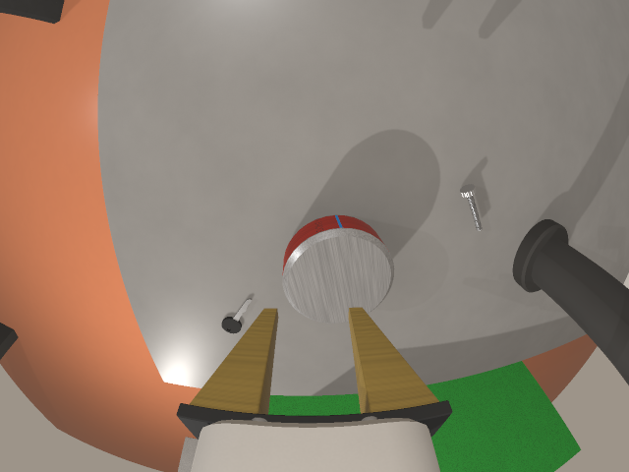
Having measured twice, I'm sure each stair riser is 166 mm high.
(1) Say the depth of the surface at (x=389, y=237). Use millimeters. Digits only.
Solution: 218
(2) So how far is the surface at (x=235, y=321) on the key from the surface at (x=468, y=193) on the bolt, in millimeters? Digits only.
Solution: 239
